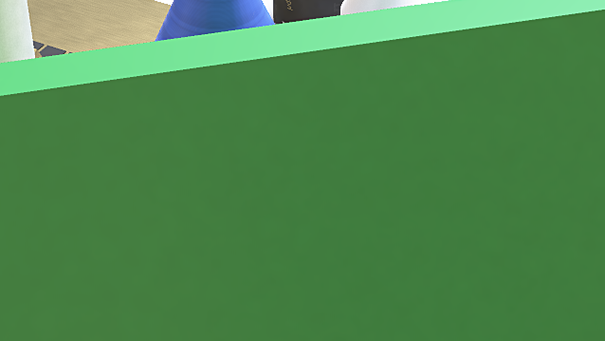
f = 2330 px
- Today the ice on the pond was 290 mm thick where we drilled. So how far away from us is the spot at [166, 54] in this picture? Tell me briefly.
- About 784 mm.
